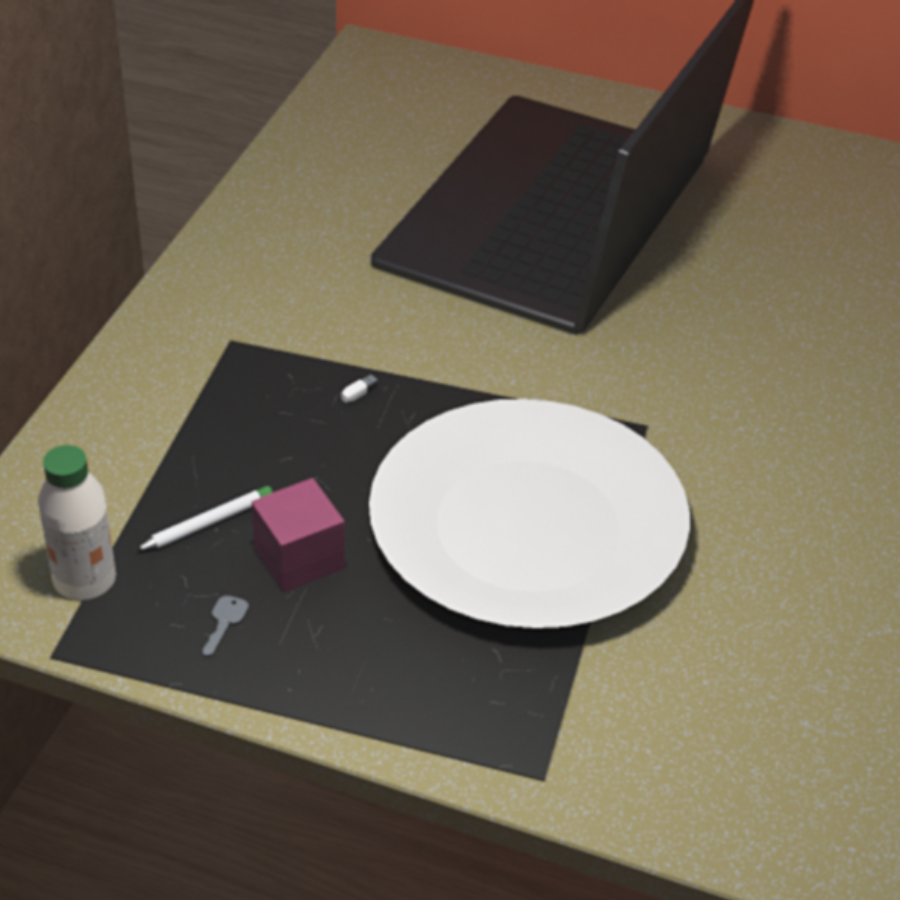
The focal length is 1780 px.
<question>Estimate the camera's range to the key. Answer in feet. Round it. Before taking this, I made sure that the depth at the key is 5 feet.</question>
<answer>5 feet</answer>
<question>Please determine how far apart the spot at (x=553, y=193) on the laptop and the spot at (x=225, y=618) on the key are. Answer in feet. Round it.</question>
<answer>roughly 2 feet</answer>
